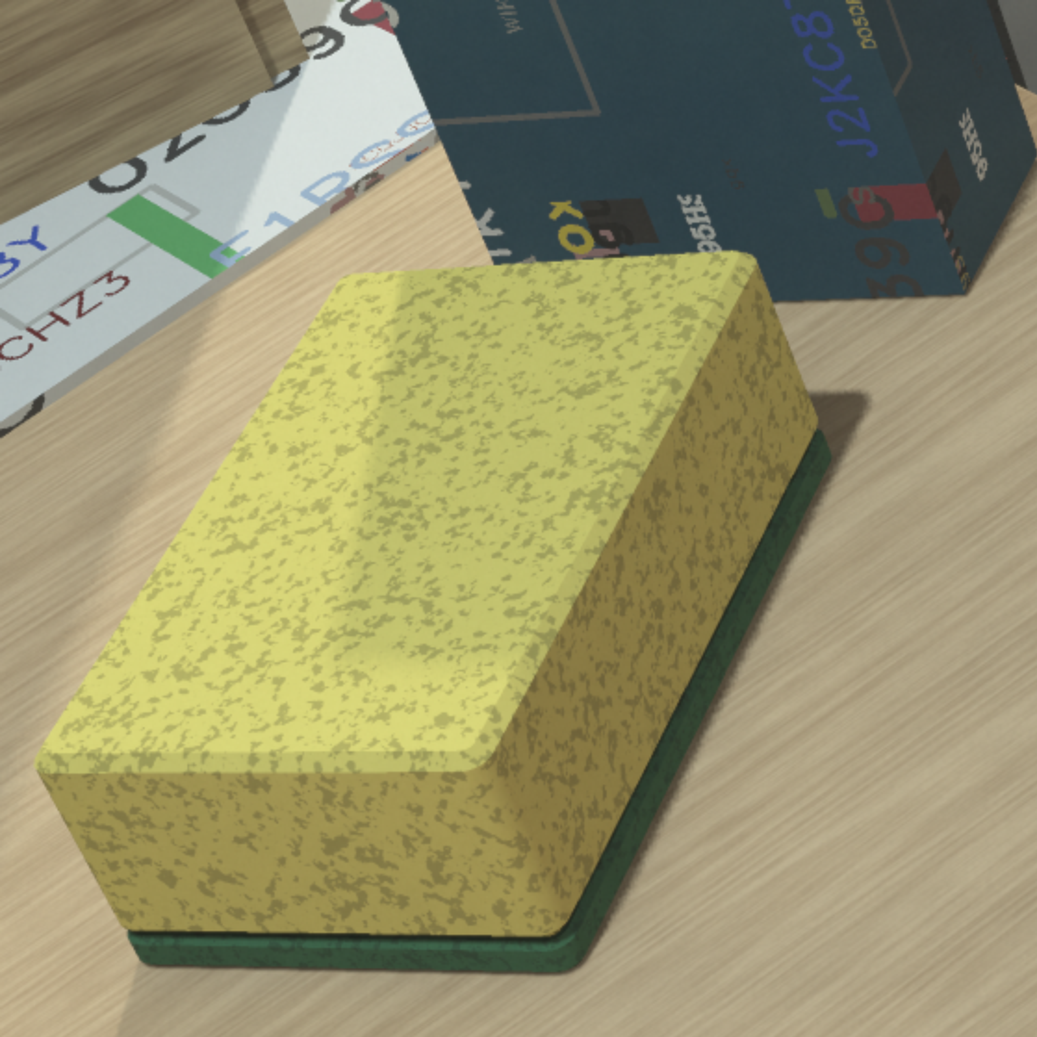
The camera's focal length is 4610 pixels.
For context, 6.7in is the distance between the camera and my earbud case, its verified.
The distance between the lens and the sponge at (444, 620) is 25.3in.
